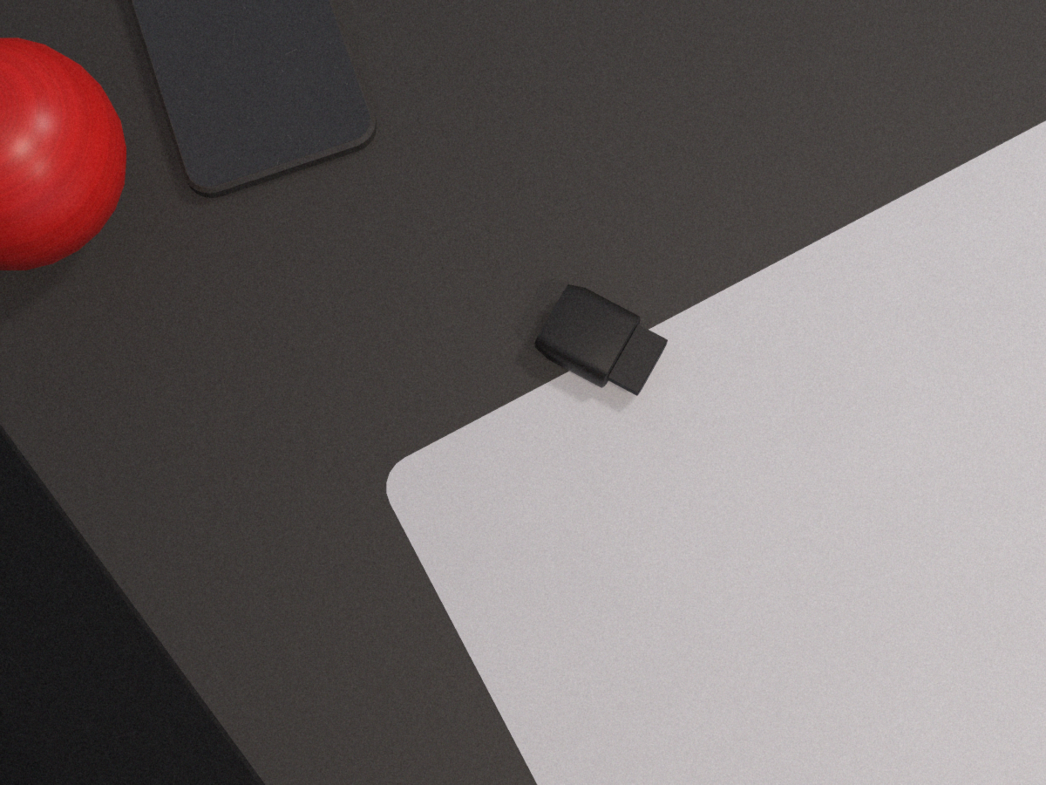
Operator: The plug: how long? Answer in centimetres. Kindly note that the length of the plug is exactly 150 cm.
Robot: 150 cm can't be right. It looks like about 4.3 cm.
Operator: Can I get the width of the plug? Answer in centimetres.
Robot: 3 cm
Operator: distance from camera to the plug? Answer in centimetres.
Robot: 55.7 cm
